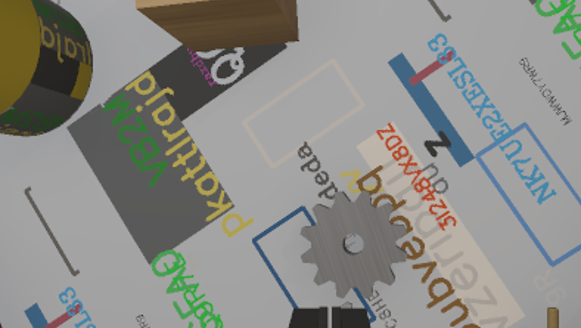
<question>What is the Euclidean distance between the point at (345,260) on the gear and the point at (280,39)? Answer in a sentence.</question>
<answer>My estimate is 102 mm.</answer>
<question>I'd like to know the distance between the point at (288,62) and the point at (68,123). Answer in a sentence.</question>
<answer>It comes to 111 mm.</answer>
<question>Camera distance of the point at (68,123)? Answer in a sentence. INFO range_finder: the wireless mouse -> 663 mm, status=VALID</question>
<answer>I'd say 239 mm.</answer>
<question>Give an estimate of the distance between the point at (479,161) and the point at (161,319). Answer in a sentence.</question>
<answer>The distance is about 161 mm.</answer>
